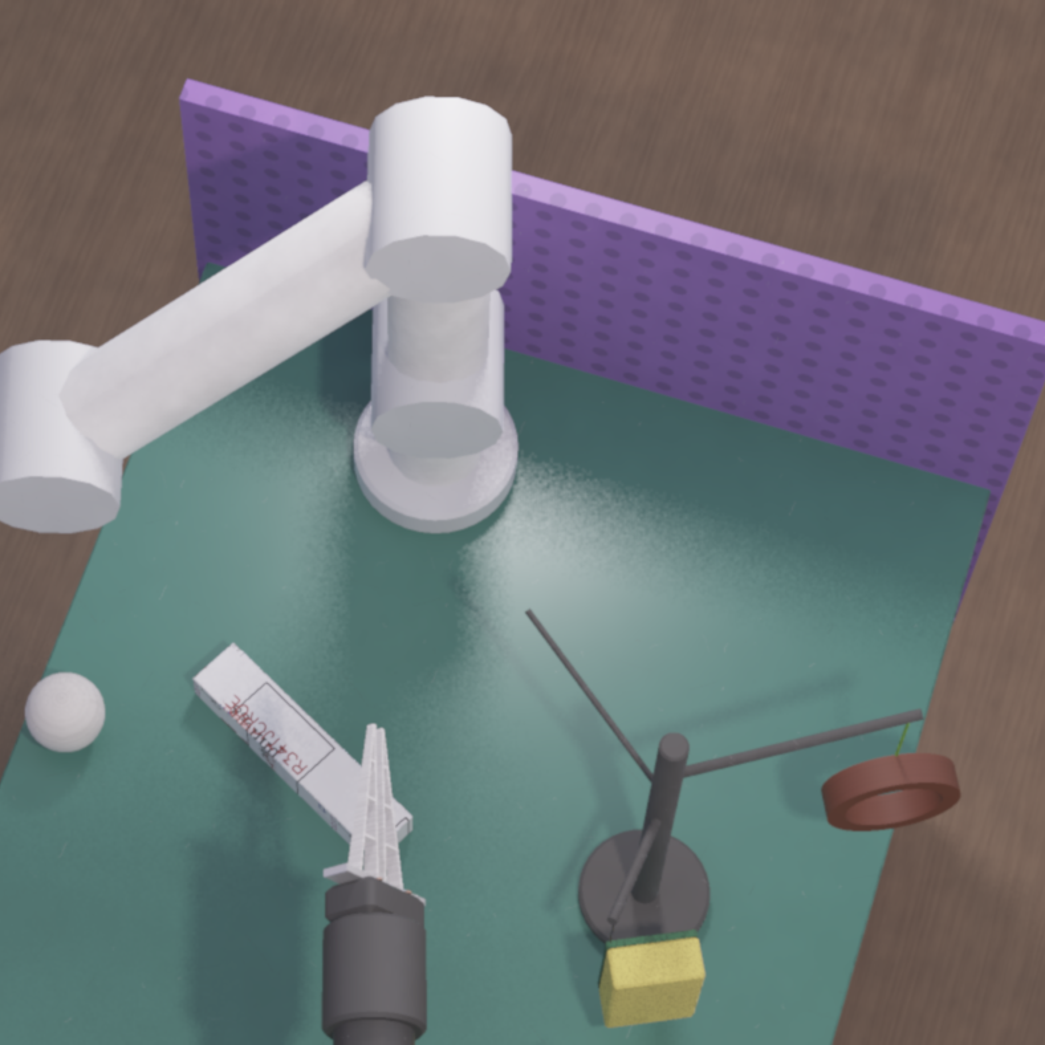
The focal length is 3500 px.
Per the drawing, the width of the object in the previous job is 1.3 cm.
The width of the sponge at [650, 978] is 8 cm.
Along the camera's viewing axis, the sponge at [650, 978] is 269 cm out.
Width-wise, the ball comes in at 7 cm.
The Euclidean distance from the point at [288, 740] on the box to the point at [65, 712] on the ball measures 19 cm.
